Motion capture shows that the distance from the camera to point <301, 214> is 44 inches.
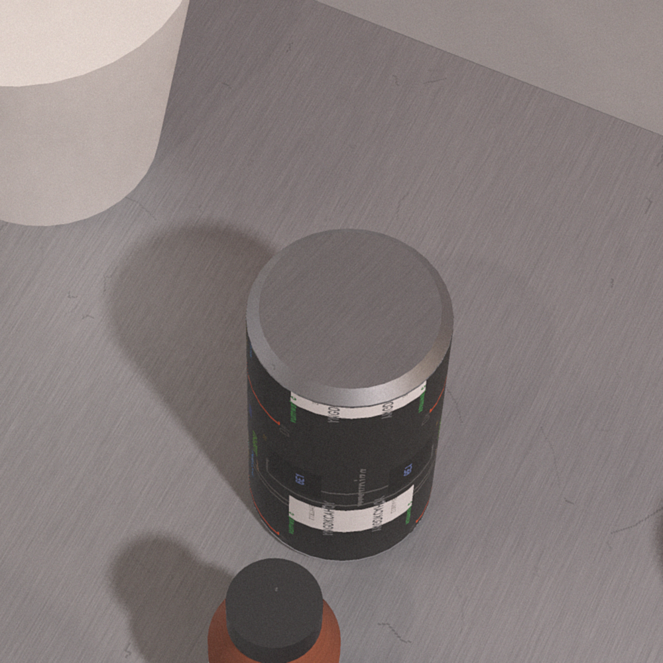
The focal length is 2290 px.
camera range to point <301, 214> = 44 inches
